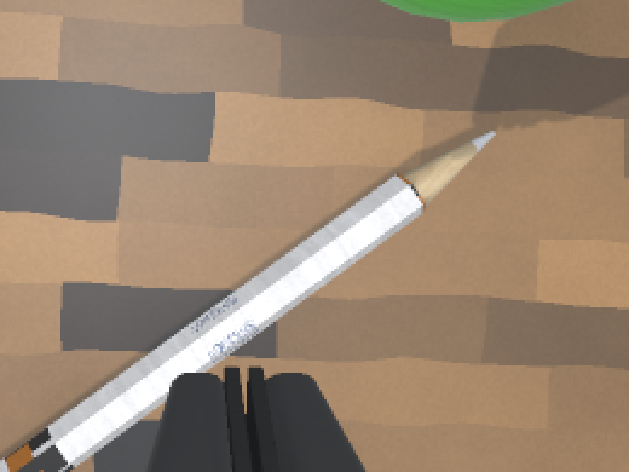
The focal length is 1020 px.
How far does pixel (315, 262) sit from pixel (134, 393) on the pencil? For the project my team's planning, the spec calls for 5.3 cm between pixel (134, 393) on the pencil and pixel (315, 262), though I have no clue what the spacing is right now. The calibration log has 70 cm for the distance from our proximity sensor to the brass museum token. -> Approx. 3.8 cm
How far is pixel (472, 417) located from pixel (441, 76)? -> Approx. 6.3 cm
